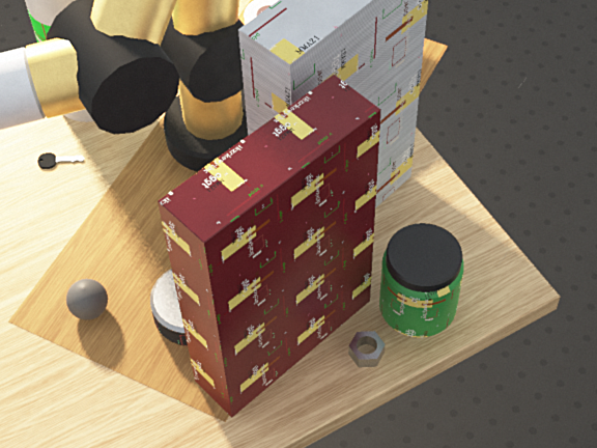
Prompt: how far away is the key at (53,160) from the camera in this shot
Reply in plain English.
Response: That's 1288 millimetres.

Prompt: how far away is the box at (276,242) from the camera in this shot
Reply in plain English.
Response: Its depth is about 934 millimetres.

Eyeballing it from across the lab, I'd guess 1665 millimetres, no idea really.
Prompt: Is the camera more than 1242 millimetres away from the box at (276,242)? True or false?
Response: False

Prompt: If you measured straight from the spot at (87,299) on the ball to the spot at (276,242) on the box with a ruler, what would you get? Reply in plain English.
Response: They're about 286 millimetres apart.

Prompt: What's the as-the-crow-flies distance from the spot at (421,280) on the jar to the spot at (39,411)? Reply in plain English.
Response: My estimate is 399 millimetres.

